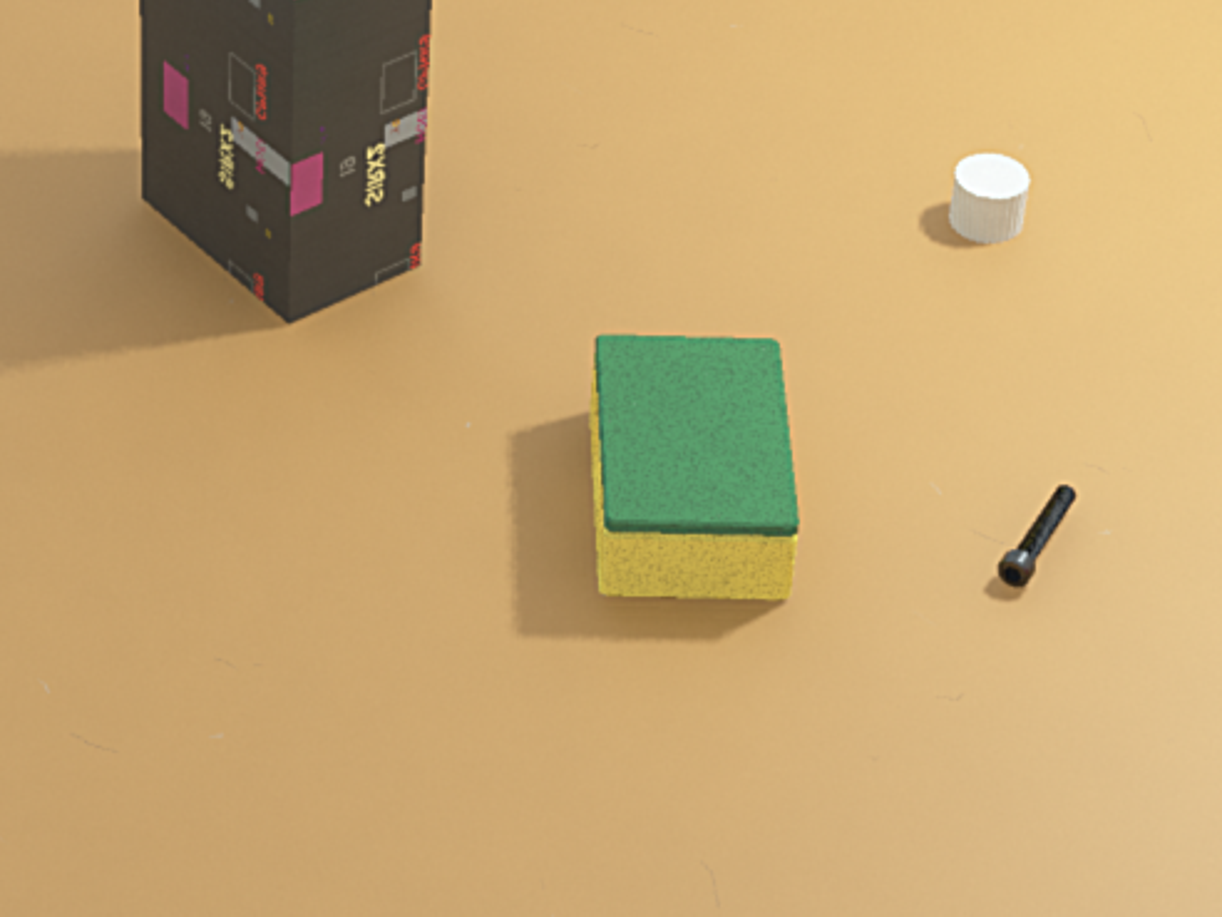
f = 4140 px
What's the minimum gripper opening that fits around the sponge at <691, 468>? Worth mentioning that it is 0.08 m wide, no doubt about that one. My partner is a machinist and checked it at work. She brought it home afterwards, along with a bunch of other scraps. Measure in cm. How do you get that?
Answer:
Actual size = 8.0 cm, as given
So the width is 8.0 cm.
